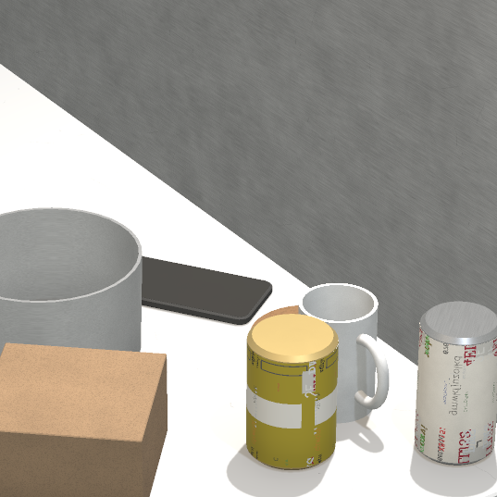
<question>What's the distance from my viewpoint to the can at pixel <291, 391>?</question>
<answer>6.6 feet</answer>
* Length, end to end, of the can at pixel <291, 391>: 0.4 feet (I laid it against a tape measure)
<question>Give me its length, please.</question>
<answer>0.4 feet</answer>
